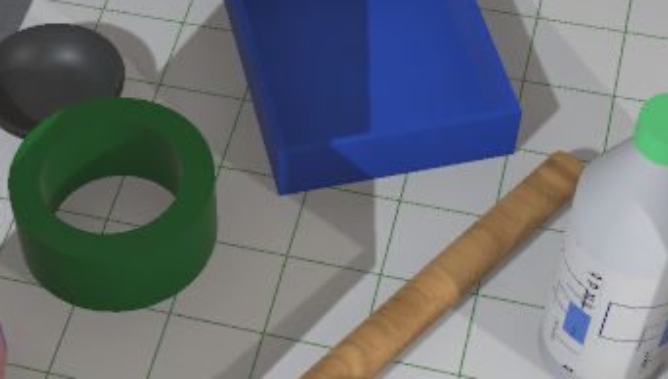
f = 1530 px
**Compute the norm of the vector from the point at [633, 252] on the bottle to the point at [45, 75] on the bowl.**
383 millimetres.

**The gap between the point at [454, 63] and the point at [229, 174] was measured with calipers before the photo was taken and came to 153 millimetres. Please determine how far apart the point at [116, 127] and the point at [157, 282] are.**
93 millimetres.

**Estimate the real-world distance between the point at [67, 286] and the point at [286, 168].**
137 millimetres.

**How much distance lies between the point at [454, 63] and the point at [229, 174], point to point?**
153 millimetres.

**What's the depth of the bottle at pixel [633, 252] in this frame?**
693 millimetres.

